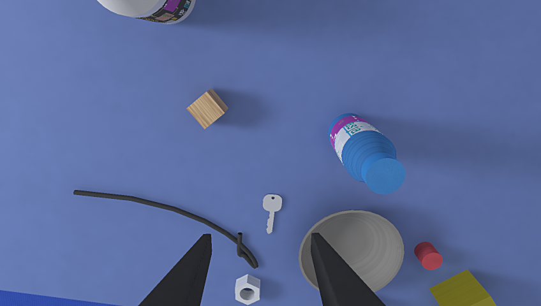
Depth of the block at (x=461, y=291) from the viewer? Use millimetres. About 400 mm
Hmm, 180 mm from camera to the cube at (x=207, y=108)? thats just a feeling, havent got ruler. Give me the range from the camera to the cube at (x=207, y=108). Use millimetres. About 326 mm
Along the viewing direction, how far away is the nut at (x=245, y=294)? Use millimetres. About 429 mm
